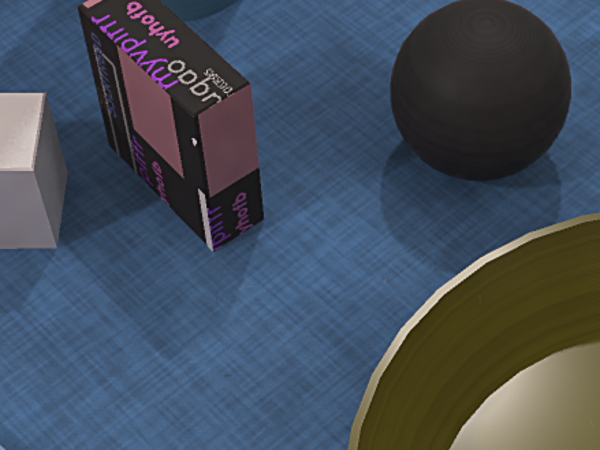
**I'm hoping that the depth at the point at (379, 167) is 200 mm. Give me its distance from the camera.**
It's 576 mm away.

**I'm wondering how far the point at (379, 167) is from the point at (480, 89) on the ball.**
~73 mm

